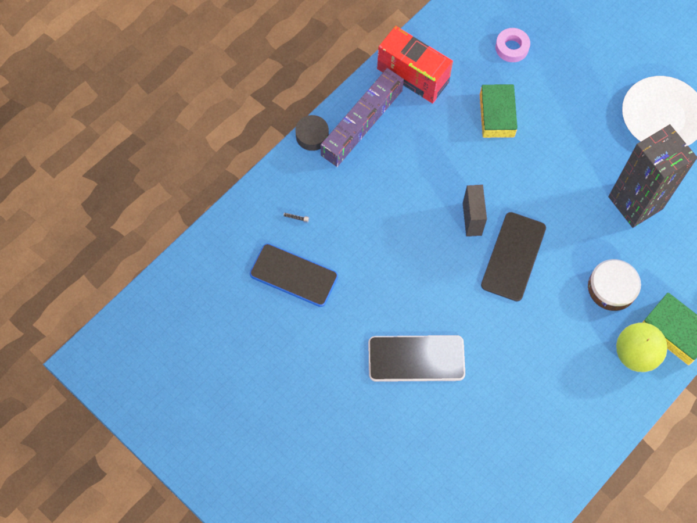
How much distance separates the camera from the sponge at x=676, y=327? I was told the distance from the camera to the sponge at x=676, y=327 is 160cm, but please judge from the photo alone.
191cm.
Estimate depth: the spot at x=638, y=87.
209cm.
